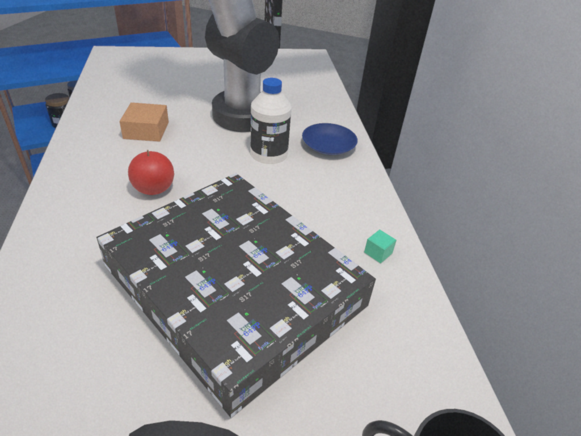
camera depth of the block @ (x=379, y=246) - 60.4 centimeters
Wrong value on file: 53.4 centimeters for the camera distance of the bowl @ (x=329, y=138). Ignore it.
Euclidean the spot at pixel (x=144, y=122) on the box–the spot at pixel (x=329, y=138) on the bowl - 32.7 centimeters
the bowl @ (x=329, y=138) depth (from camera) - 84.1 centimeters
